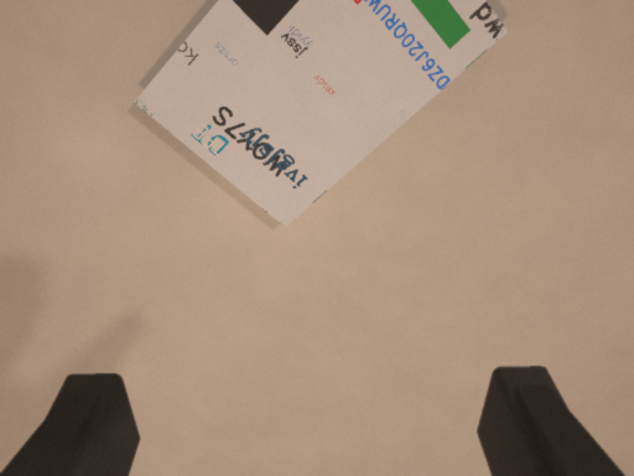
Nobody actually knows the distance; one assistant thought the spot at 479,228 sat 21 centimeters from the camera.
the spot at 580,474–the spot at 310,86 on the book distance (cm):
26.3
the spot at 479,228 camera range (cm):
37.3
